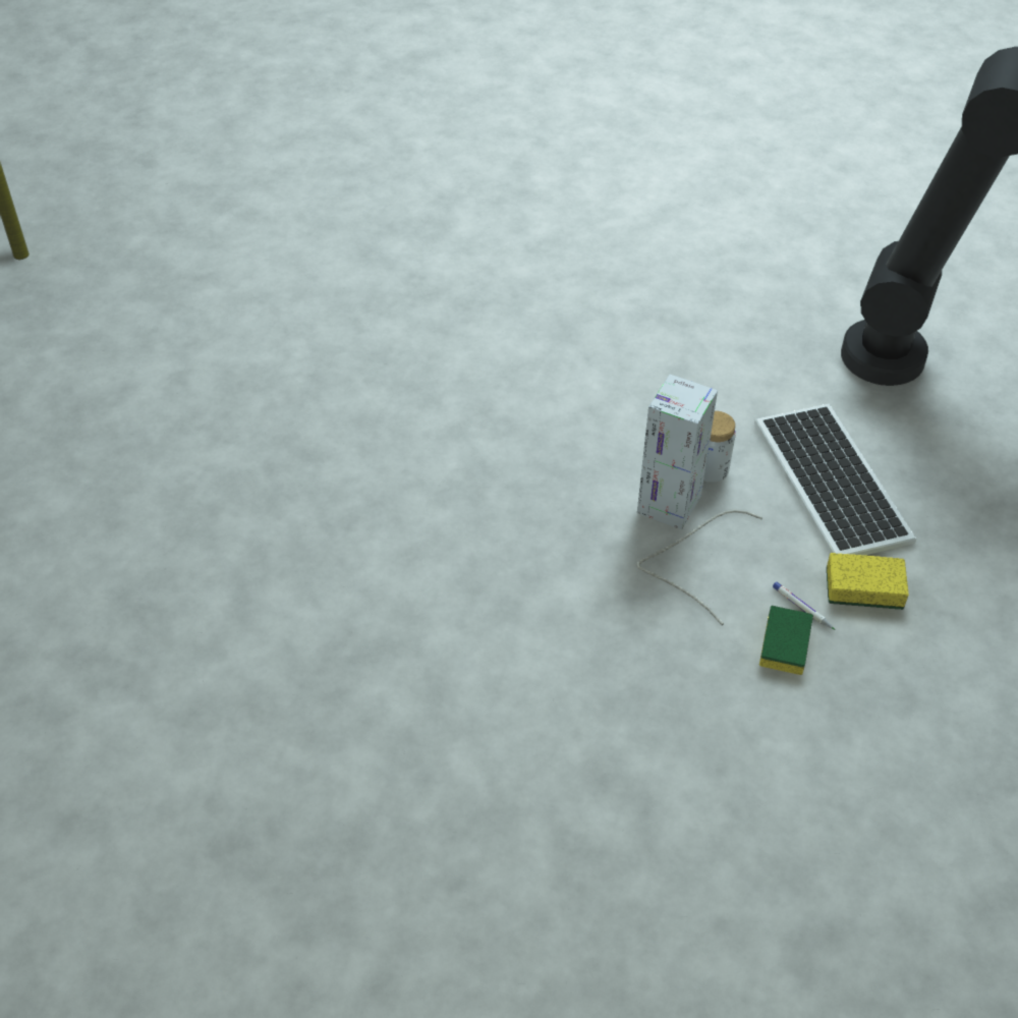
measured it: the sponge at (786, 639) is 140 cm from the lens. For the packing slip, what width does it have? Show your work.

Distance = 140.0 cm (given)
Endpoints: (765, 636), (807, 644)
Span in pixels = sqrt((807 - 765)^2 + (644 - 636)^2) = 43 px
Focal length ≈ 1400 px
Real span = distance * span in pixels / focal length = 140.0 * 43 / 1400 = 4.3 cm
